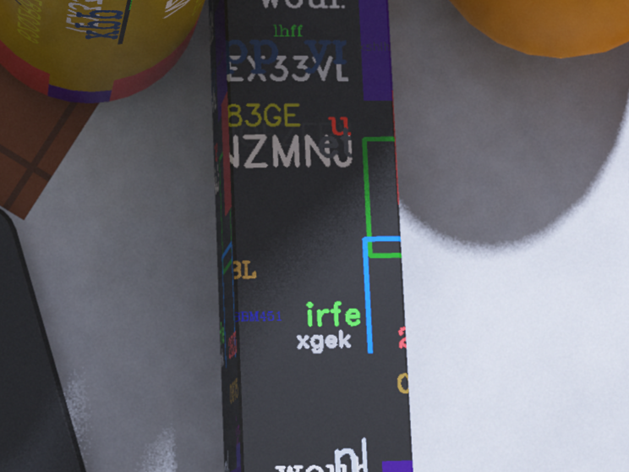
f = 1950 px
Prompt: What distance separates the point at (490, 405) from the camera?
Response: 568 mm

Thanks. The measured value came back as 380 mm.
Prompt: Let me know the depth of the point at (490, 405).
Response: 380 mm

